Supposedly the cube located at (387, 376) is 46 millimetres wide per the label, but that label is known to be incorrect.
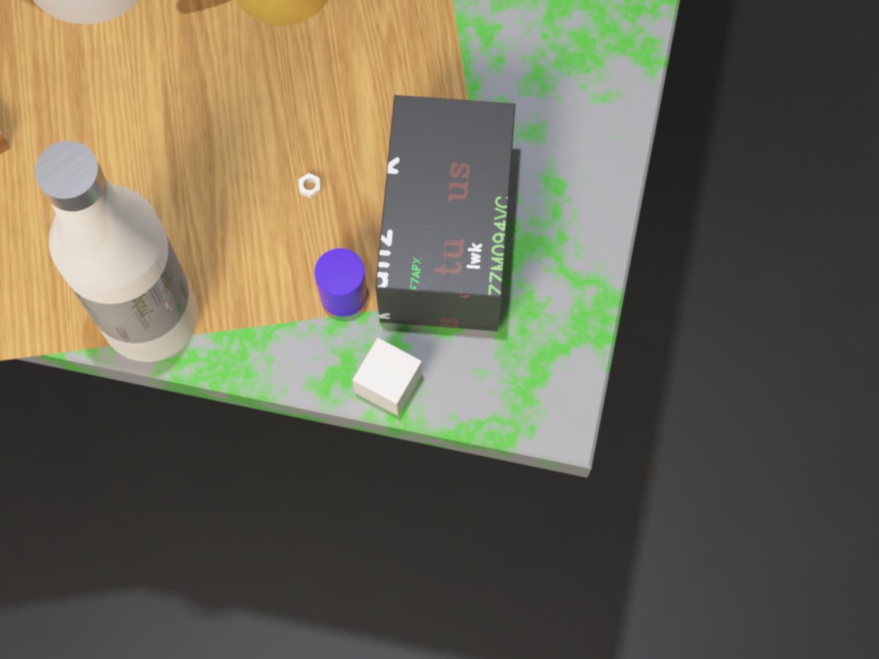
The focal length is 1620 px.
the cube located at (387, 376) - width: 33 millimetres.
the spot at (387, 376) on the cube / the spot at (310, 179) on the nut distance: 147 millimetres.
